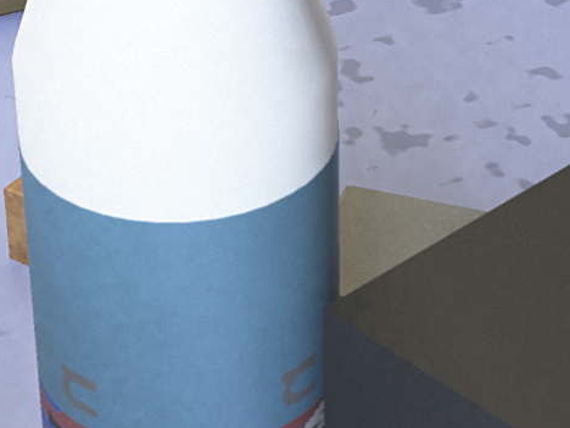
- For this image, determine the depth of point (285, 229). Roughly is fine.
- I'd say 36 centimeters.
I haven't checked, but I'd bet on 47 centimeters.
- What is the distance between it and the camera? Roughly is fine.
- About 36 centimeters from the camera.
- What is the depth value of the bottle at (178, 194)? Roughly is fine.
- Estimated at 35 centimeters.
